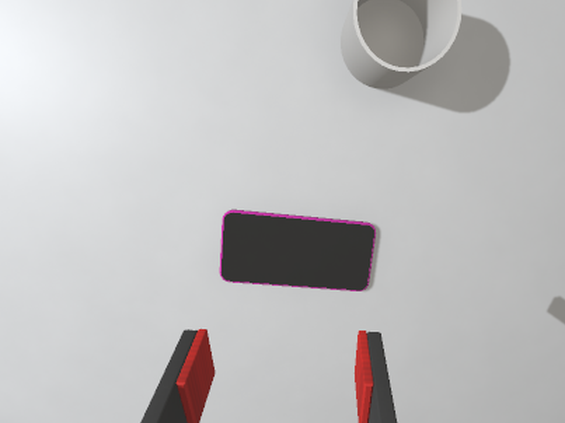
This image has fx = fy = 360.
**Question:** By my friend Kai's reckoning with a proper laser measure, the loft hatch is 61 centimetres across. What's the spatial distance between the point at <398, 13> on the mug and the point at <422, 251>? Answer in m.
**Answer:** The distance is about 0.239 metres.

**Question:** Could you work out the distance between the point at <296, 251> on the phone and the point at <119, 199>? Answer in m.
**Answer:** Roughly 0.183 metres.

